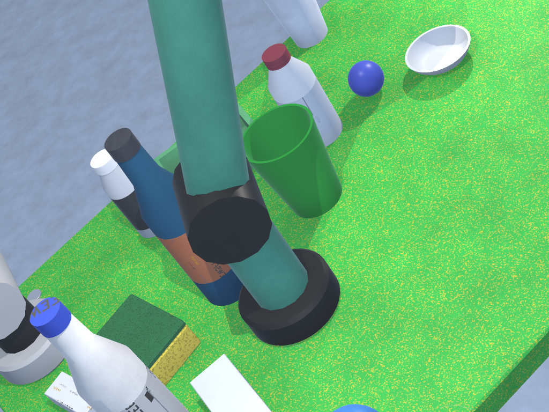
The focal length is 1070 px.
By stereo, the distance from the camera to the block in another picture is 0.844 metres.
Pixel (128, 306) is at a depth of 1.155 metres.
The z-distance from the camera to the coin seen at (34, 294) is 1.308 metres.
